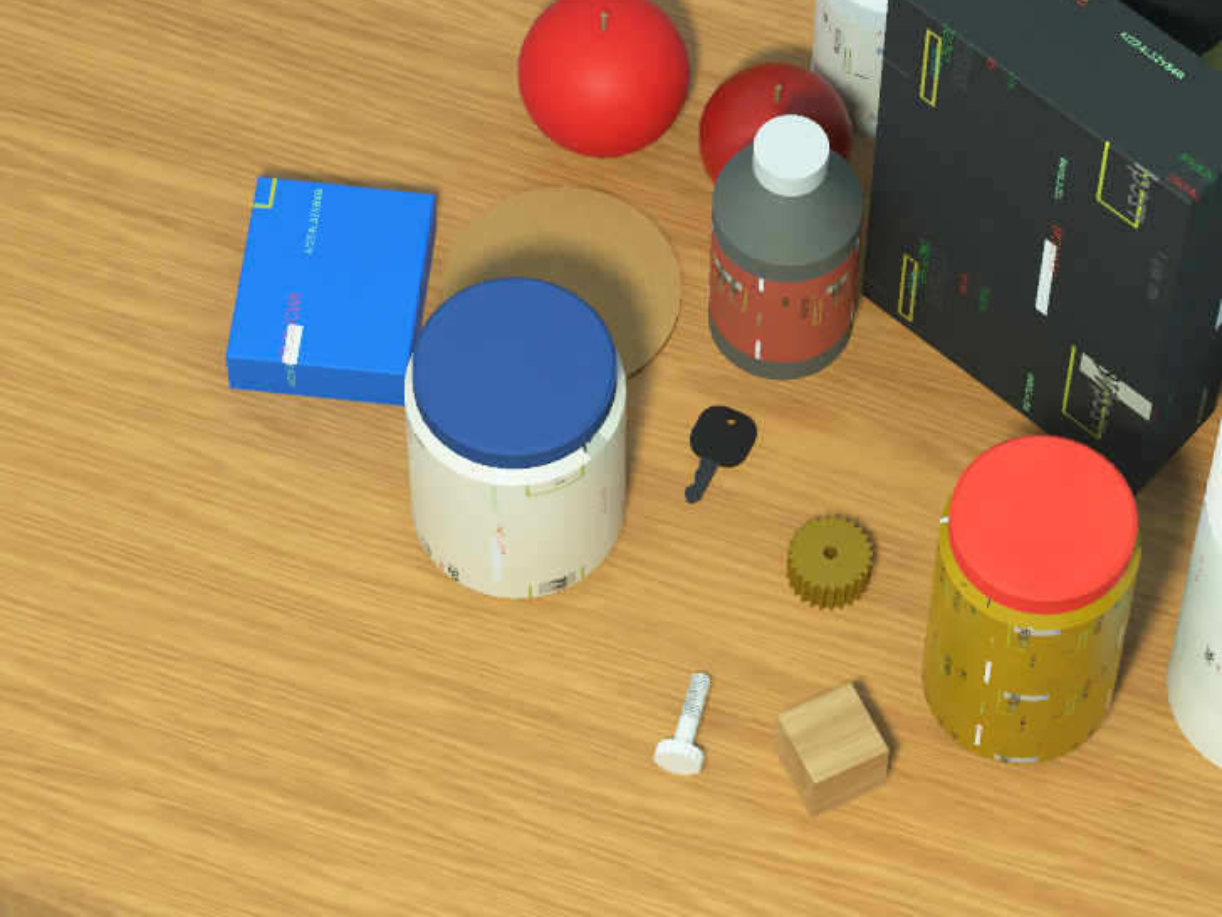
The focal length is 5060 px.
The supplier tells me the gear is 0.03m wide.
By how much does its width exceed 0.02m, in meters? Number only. 0.01
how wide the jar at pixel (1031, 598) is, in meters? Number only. 0.07
